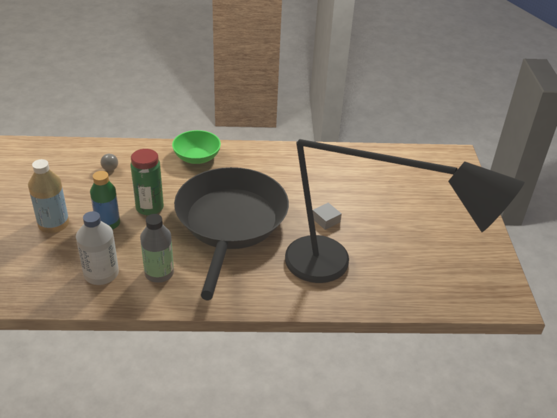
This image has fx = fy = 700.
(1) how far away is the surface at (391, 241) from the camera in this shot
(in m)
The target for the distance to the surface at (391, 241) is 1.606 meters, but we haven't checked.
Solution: approximately 1.462 meters
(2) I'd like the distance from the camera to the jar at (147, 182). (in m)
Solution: approximately 1.426 meters
